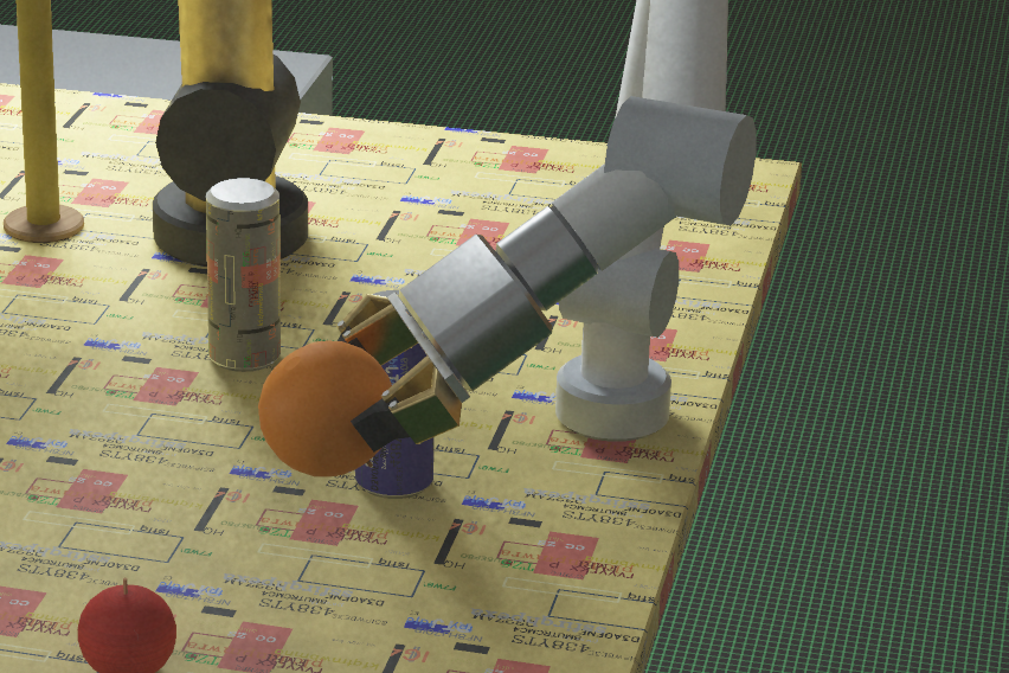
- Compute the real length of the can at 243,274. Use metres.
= 0.14
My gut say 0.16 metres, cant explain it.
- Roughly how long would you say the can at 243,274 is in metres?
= 0.14
